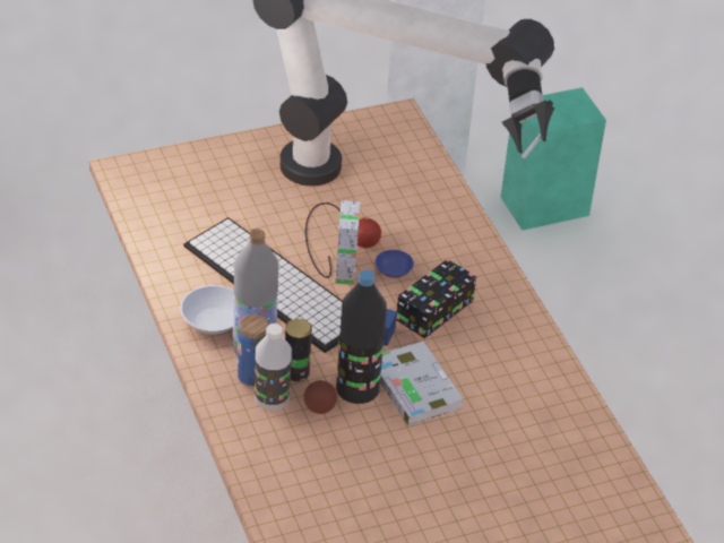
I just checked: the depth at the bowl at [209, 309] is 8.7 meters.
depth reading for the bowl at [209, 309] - 8.7 meters
